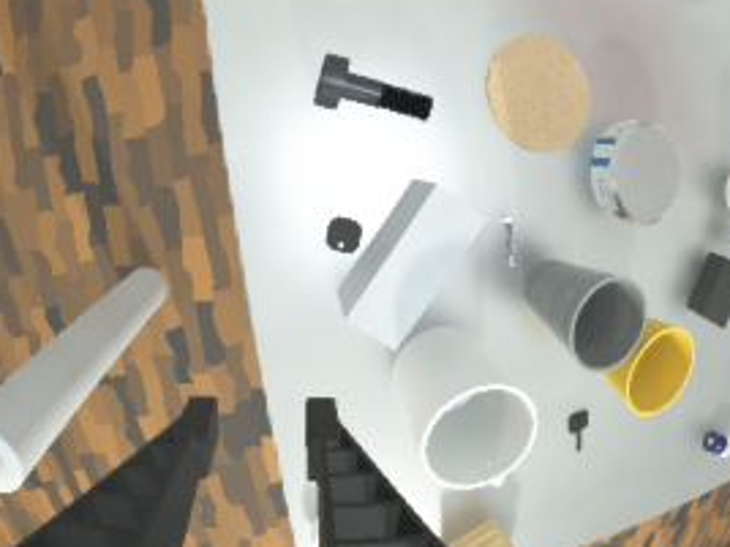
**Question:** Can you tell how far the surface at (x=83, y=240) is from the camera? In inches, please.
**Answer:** 34.7 inches

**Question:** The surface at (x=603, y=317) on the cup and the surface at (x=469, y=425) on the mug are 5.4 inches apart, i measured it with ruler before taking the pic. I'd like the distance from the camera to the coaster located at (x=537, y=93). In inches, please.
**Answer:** 13.4 inches

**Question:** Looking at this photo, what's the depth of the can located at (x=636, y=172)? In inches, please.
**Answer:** 13.2 inches

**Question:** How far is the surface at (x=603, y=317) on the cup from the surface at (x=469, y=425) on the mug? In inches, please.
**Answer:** 5.4 inches

